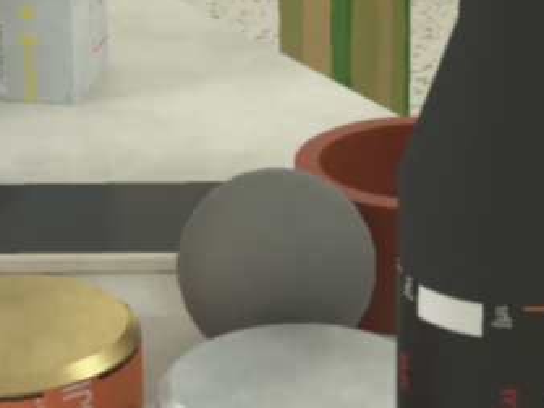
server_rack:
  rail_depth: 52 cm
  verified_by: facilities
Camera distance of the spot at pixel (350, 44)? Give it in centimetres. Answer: 227.5 cm
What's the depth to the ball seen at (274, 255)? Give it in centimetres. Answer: 74.2 cm
